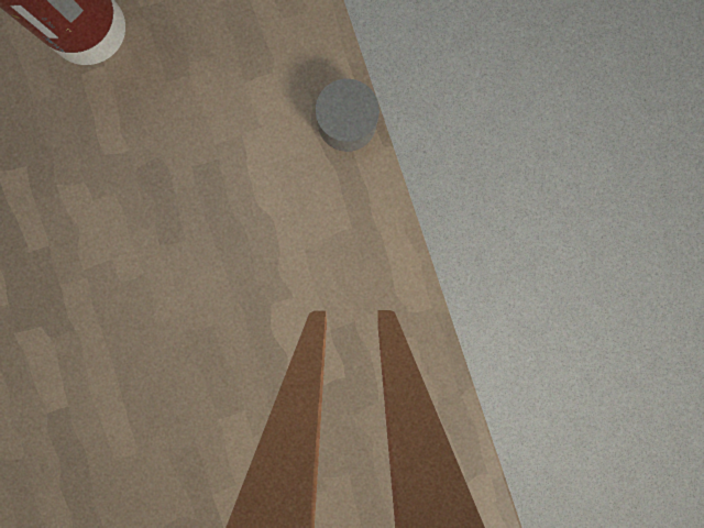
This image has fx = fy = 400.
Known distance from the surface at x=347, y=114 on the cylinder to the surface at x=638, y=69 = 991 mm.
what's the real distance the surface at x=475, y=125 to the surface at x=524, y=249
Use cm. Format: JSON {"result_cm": 28.4}
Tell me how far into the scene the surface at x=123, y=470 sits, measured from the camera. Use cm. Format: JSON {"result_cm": 19.8}
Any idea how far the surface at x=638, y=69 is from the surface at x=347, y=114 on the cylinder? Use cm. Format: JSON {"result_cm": 99.1}
